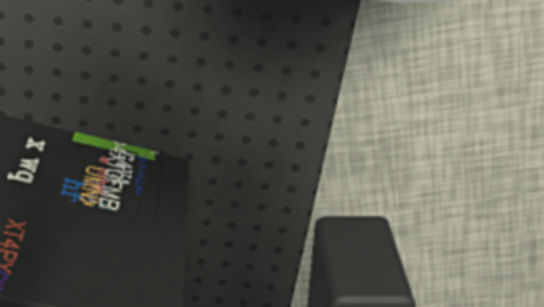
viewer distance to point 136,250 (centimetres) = 20.1
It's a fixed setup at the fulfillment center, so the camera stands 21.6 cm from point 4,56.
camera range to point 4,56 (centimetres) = 21.6
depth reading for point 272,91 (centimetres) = 22.8
